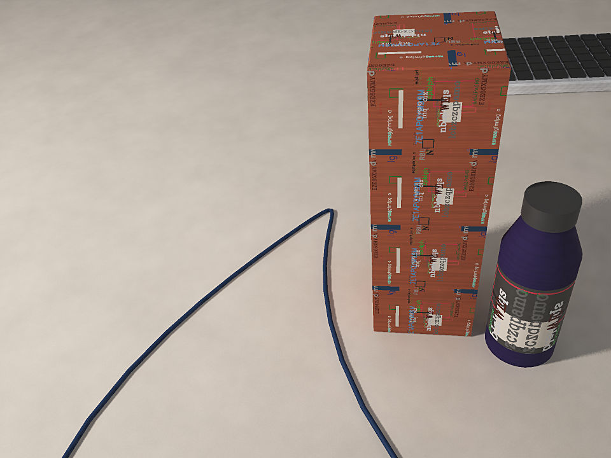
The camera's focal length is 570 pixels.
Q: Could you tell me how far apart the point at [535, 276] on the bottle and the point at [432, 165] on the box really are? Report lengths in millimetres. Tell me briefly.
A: Roughly 89 millimeters in a straight line.
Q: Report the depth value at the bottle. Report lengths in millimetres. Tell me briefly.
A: Somewhere near 326 millimeters.
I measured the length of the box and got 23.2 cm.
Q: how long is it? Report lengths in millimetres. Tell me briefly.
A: It's 232 millimeters, as stated.
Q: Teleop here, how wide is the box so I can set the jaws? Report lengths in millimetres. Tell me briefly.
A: 74 millimeters
